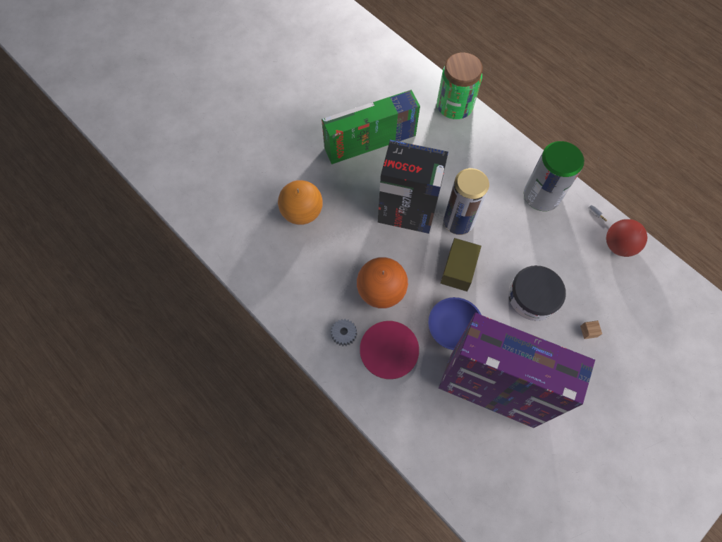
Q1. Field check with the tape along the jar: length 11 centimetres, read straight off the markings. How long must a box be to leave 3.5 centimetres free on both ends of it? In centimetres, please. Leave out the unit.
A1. 18

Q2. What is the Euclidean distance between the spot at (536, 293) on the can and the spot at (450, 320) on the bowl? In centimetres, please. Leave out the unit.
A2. 13.6

